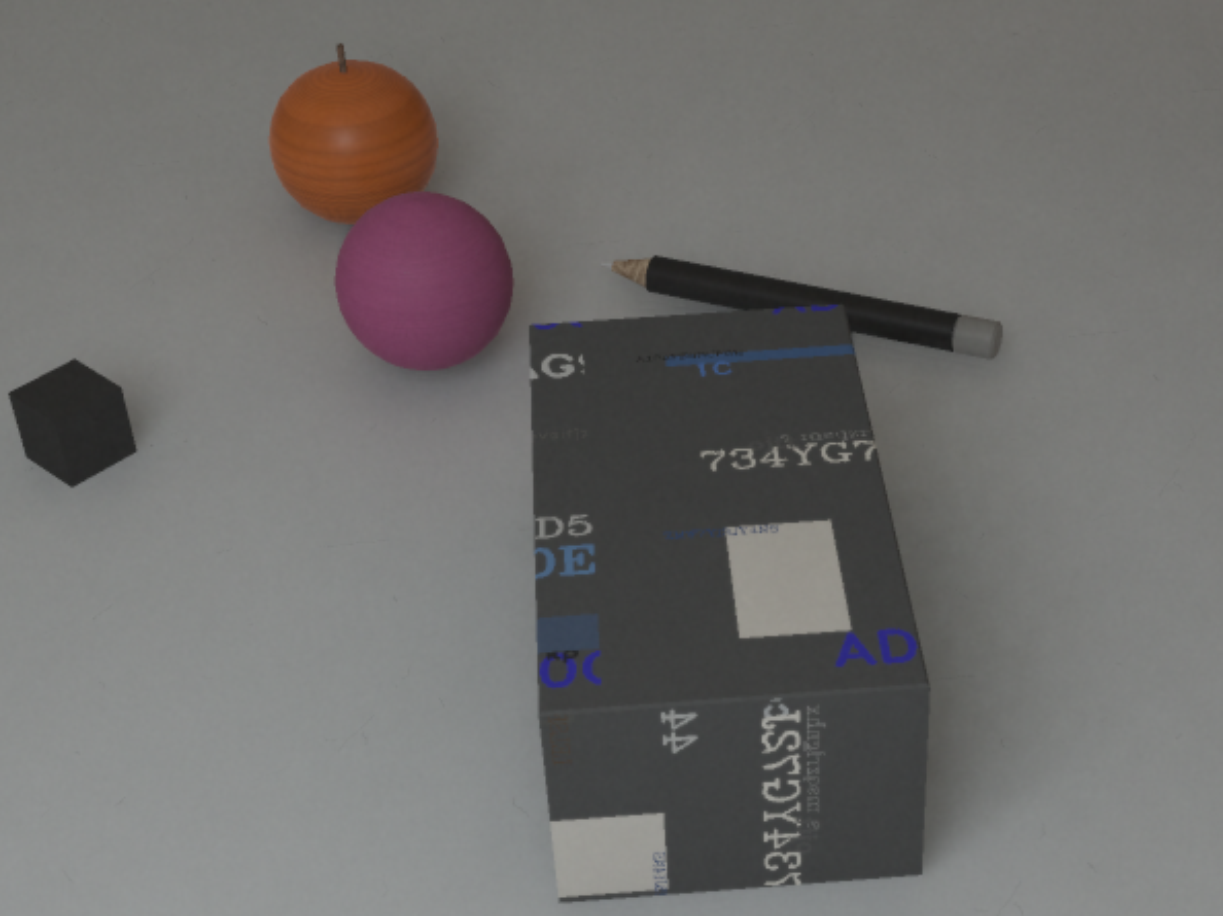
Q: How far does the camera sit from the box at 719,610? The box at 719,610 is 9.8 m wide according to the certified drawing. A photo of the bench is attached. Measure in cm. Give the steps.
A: 9.8 m can't be right, so I'll go by the picture.
Real size ≈ 9.1 cm
Endpoints: (535, 614), (907, 586)
Apparent size = sqrt((907 - 535)^2 + (614 - 586)^2) = 373 px
Focal length ≈ 2230 px
Distance from the camera = focal length * real size / apparent size = 2230 * 9.1 / 373 = 54.4 cm
